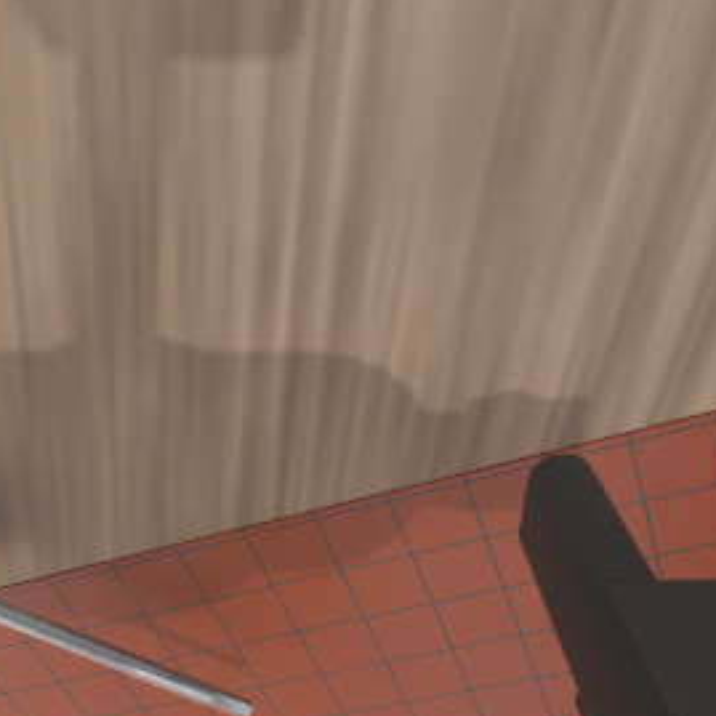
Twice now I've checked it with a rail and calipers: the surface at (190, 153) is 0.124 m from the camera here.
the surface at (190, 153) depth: 0.124 m.
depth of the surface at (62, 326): 0.147 m.
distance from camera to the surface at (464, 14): 0.112 m.
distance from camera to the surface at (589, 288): 0.148 m.
